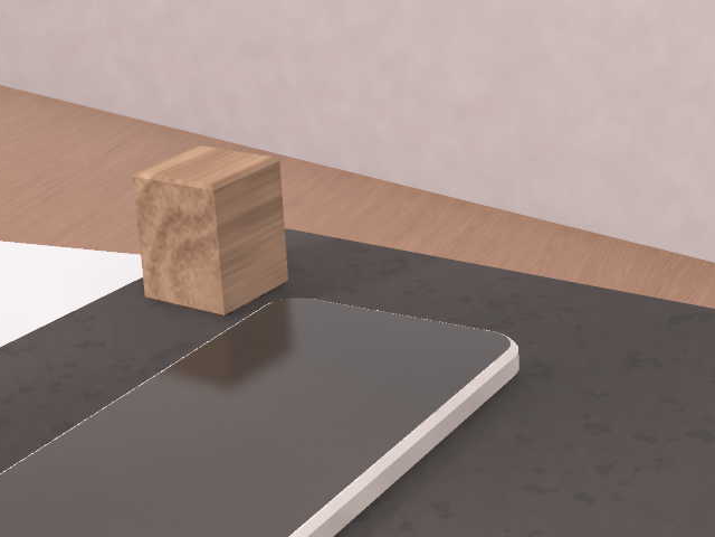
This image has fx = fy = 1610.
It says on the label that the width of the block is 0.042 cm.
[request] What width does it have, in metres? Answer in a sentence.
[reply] About 0.042 m, going by the photo. Is 0.042 cm a typo?
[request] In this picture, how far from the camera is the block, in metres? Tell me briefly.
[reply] Estimated at 0.446 m.
